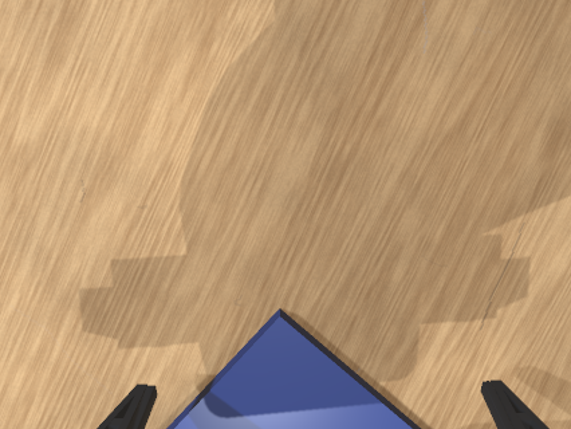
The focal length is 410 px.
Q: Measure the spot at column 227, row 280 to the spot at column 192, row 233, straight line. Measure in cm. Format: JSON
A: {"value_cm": 1.9}
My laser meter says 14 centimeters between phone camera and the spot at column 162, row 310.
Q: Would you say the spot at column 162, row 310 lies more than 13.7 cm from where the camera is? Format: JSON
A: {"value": true}
